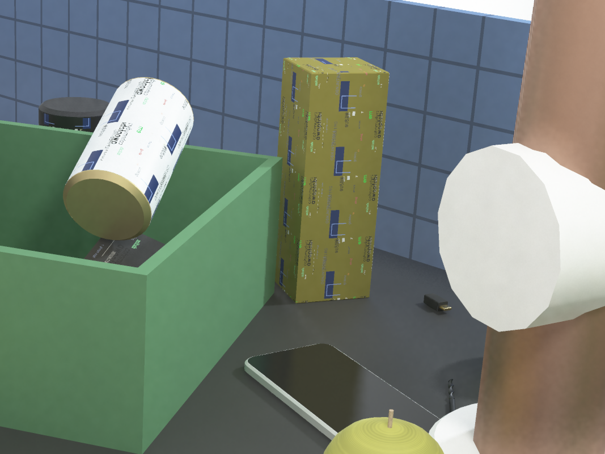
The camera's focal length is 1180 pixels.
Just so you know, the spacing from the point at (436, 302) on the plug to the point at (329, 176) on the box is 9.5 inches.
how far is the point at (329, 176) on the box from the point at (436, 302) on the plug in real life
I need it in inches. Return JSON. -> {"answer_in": 9.5}
